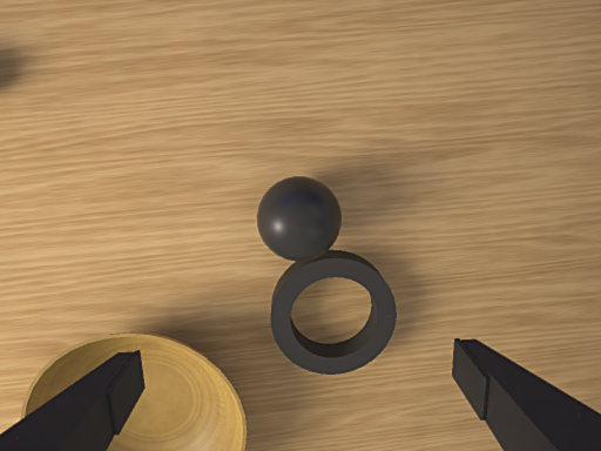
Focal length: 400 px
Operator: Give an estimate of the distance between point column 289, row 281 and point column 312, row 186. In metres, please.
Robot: 0.089
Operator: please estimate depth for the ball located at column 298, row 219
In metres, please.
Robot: 0.285
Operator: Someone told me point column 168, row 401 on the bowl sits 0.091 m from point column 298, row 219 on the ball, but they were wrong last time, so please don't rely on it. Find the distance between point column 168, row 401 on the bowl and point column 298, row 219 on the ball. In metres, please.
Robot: 0.233
